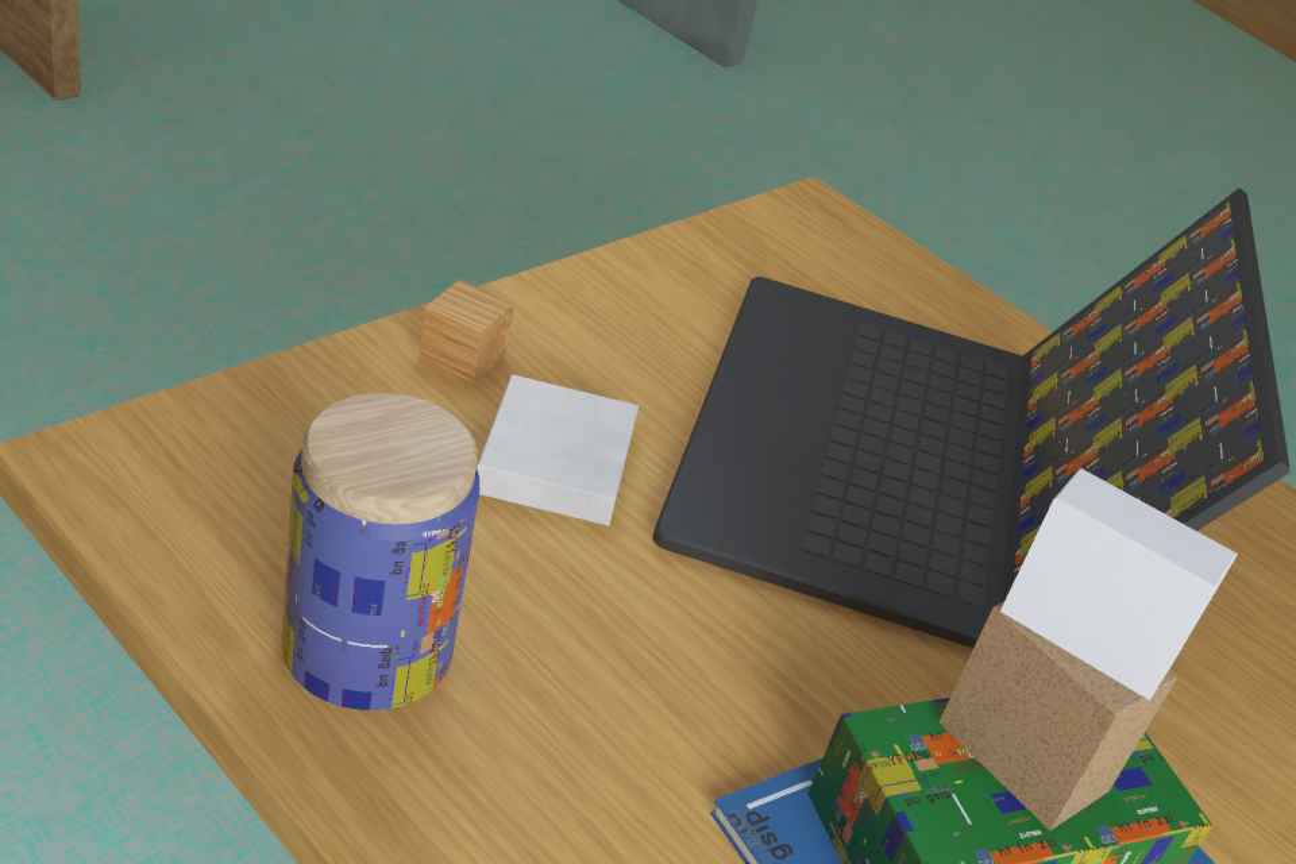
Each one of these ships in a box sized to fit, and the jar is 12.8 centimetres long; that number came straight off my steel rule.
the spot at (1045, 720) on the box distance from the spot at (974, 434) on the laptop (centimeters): 31
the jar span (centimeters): 12.8
